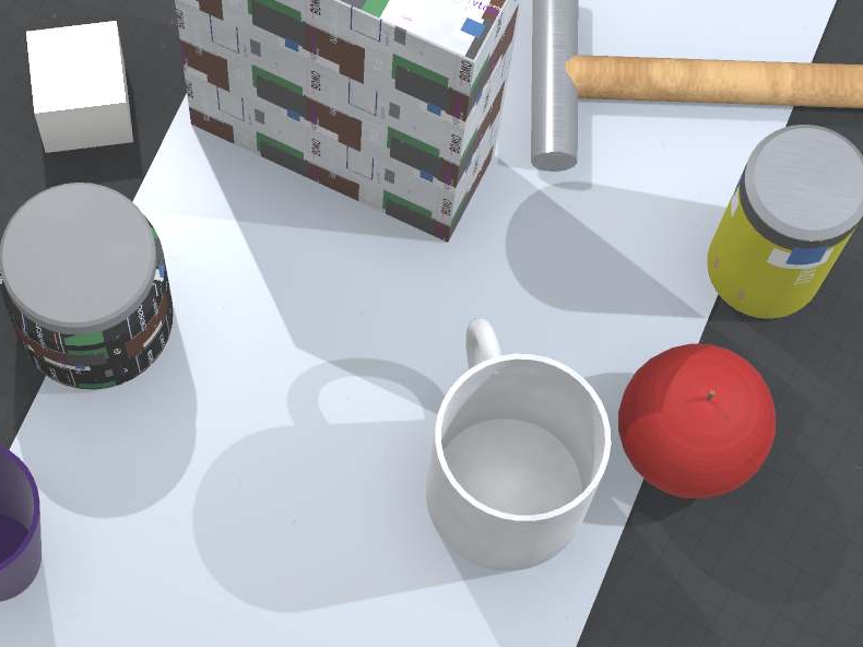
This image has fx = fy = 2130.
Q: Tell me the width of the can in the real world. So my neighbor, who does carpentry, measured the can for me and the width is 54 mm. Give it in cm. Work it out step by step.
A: True size = 5.4 cm (your figure)
There's nothing to calculate: the width is 5.4 cm.
